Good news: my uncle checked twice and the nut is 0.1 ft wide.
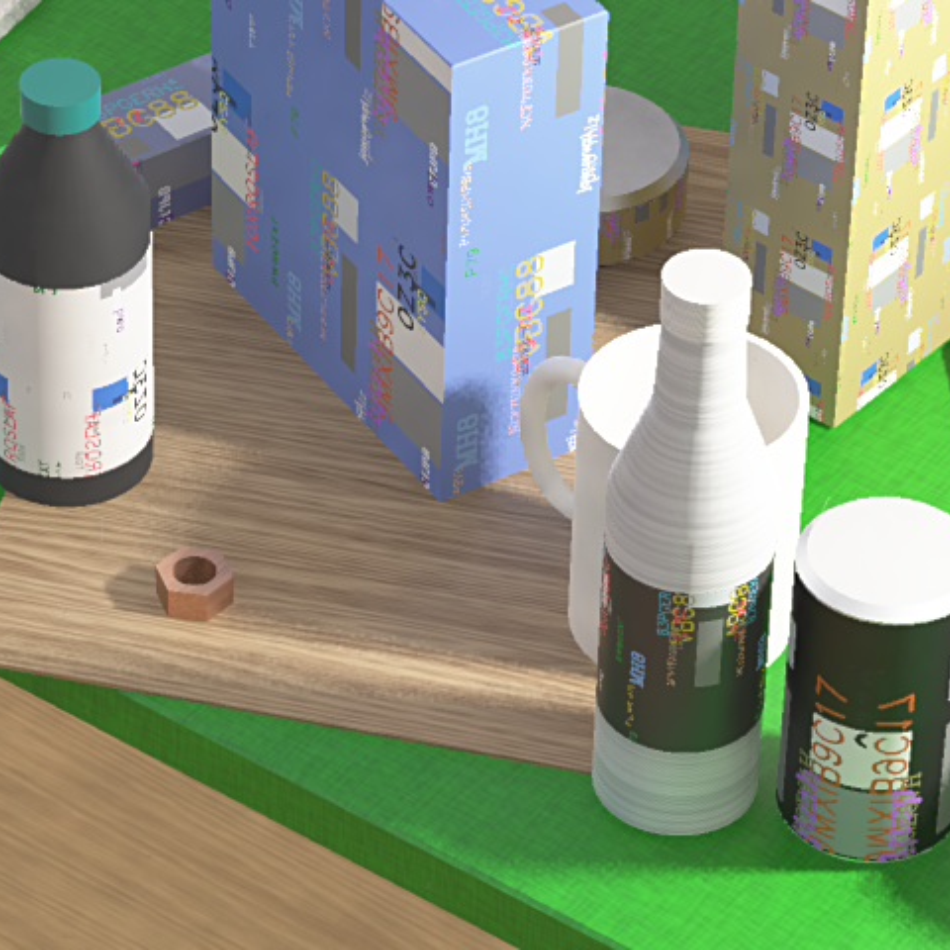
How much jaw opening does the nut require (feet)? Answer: 0.1 ft
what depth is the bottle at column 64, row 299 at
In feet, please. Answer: approx. 8 ft
